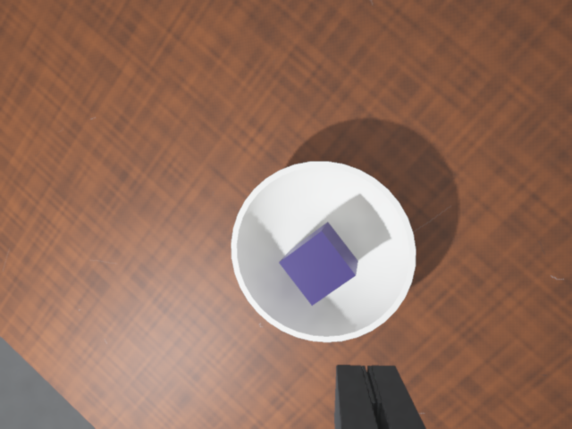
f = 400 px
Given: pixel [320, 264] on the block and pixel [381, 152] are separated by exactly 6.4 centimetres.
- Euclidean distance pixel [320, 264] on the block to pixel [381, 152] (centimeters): 6.4
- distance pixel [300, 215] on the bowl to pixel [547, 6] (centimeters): 14.4
